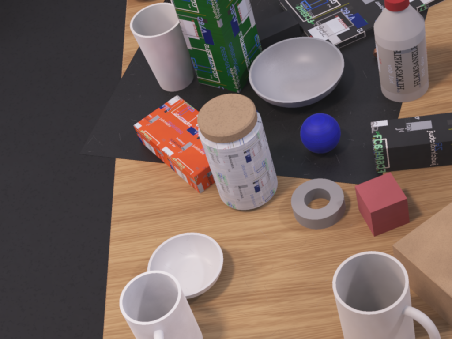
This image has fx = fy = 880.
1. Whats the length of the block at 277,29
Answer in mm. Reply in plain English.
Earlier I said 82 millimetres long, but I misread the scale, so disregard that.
I make the block at 277,29 about 60 millimetres.
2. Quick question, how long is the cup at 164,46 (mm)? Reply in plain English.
About 126 millimetres, I think.
